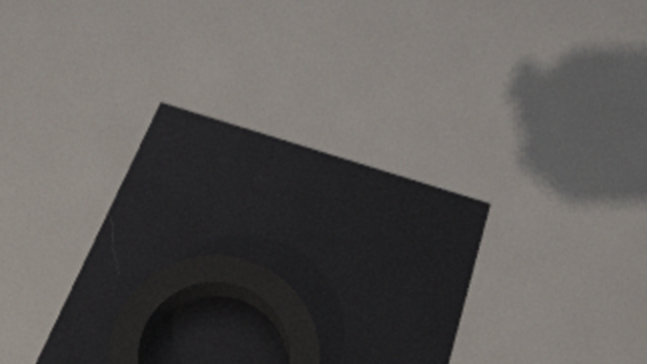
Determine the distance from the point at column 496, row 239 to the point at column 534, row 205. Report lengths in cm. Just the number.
3.2
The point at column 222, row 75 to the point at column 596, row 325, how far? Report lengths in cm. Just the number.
25.8
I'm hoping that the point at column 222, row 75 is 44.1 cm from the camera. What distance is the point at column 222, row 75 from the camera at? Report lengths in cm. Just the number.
47.1
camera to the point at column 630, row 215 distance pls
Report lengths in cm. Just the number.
44.9
